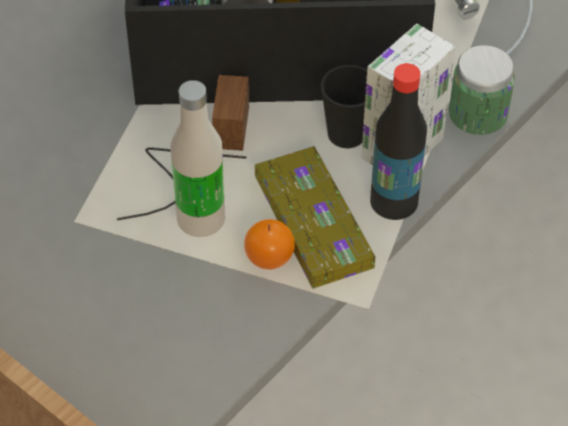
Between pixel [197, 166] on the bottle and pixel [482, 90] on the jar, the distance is 1.3 feet.
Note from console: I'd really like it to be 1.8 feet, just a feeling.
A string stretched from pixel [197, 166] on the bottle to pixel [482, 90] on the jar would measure 1.3 feet.
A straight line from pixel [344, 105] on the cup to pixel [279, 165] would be 0.4 feet long.
